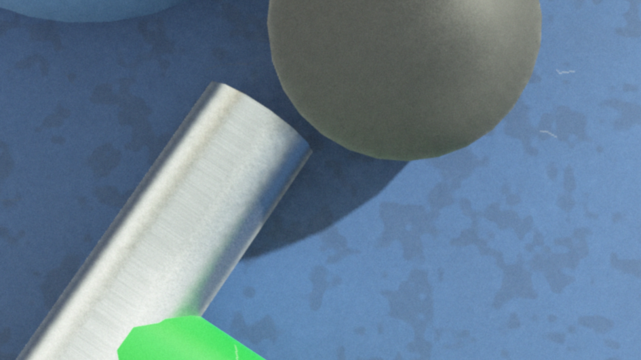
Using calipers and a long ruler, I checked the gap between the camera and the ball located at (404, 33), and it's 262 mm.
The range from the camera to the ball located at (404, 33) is 262 mm.
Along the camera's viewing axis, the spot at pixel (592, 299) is 306 mm out.
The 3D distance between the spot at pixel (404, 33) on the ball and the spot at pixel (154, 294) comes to 73 mm.
